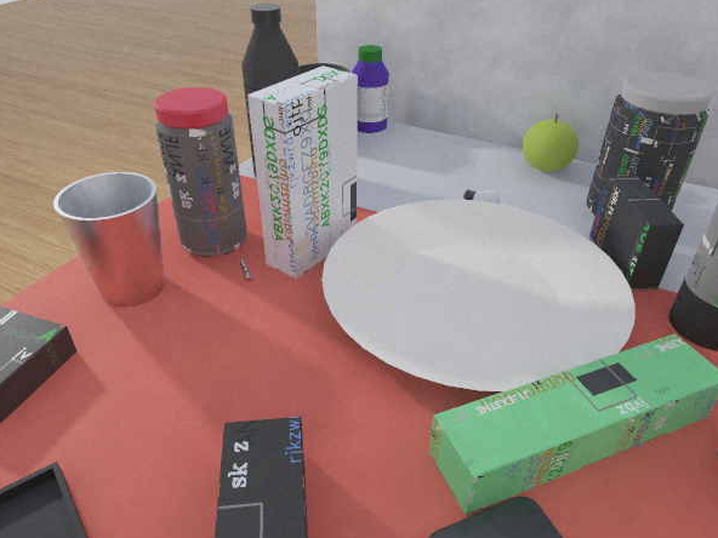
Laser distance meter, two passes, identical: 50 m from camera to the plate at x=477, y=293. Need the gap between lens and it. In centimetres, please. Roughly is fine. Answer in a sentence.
It looks closer to 50 cm, so I'd double-check that 50 m.
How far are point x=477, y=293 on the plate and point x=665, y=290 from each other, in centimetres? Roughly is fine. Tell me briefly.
~17 cm
